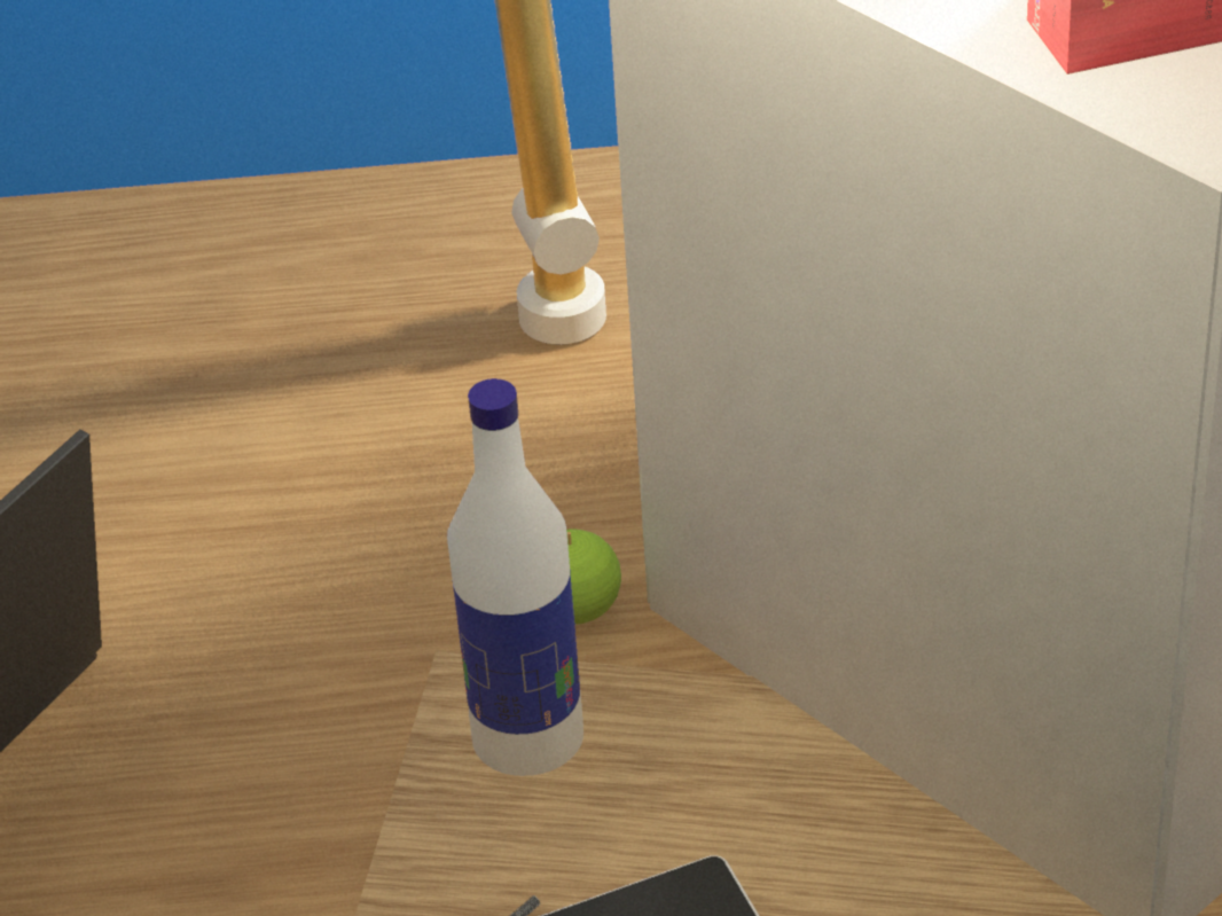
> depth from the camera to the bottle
1.89 meters
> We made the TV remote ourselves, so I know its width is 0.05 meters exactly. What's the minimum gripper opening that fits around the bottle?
0.07 meters
